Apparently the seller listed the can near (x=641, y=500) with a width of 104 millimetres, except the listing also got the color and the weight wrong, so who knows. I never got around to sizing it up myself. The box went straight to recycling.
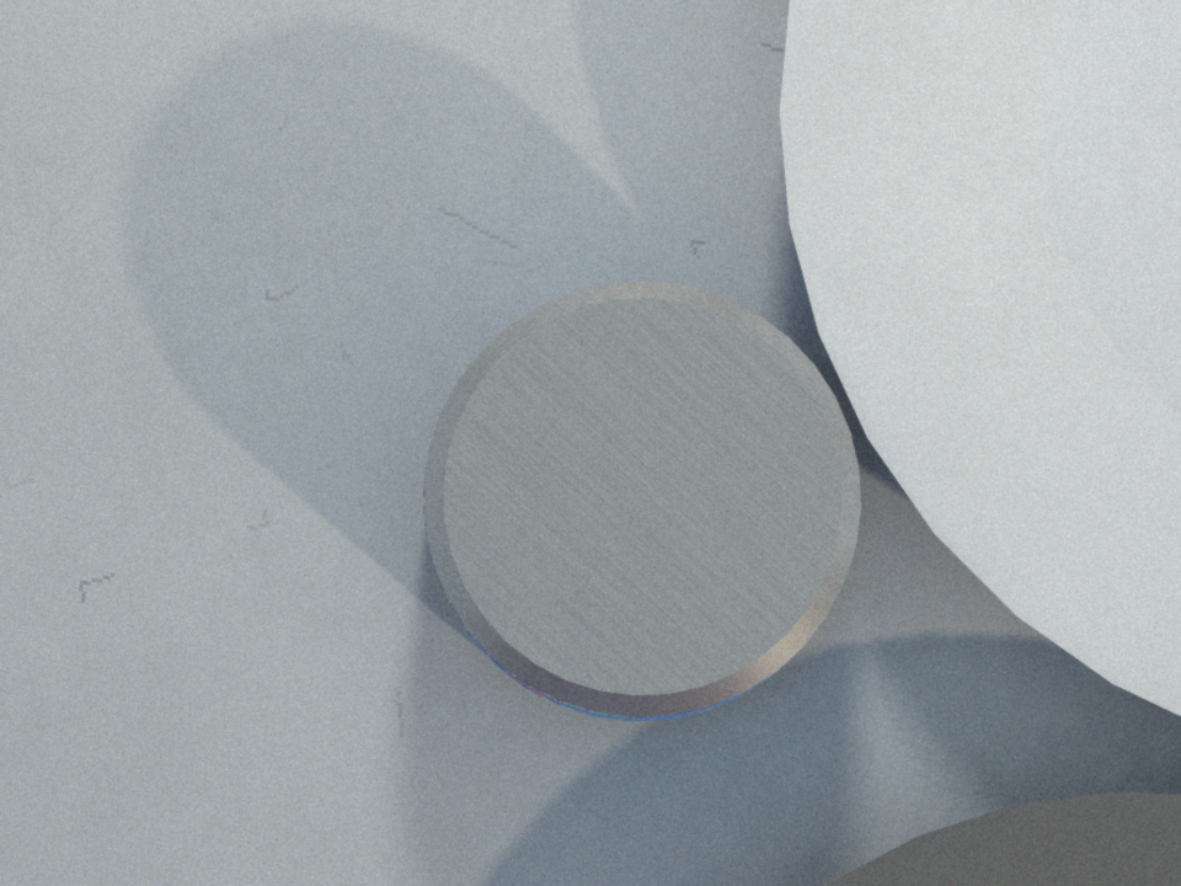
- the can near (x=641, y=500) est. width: 84 millimetres
